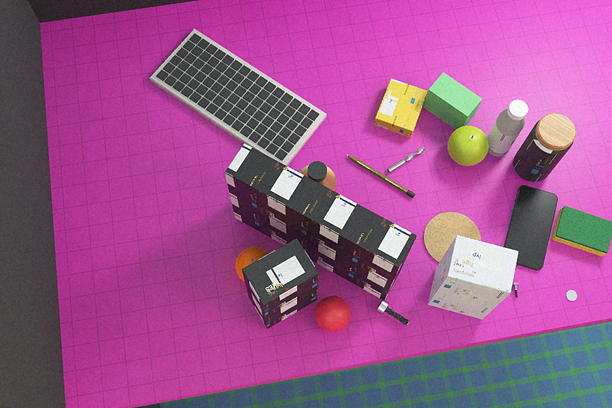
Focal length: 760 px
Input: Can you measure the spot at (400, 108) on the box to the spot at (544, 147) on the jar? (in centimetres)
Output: 26.3 cm
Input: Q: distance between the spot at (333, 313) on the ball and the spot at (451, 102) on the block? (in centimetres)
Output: 42.2 cm
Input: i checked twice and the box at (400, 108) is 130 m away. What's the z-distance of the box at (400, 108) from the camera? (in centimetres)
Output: 130 m can't be right. It looks like about 134.6 cm.
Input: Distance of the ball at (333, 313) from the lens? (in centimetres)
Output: 118.7 cm
